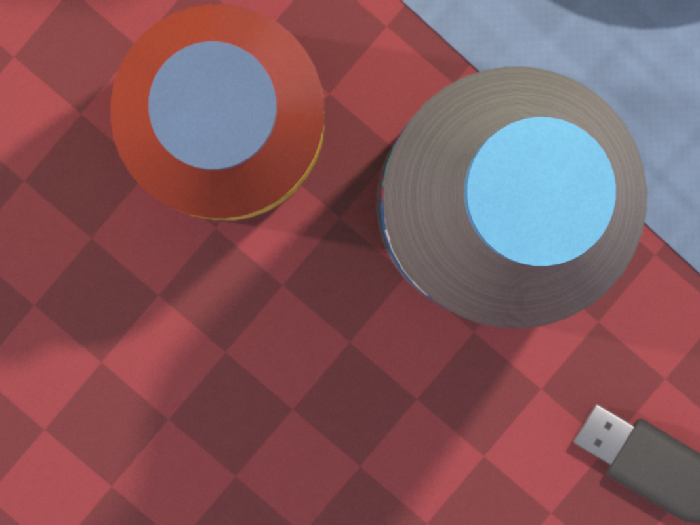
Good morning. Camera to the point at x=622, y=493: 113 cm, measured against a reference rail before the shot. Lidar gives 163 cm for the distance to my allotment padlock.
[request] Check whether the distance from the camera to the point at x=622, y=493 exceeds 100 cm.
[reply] yes
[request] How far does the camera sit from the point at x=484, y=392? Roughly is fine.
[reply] 113 cm
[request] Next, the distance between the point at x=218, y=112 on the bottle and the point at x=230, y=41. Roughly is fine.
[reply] 3 cm
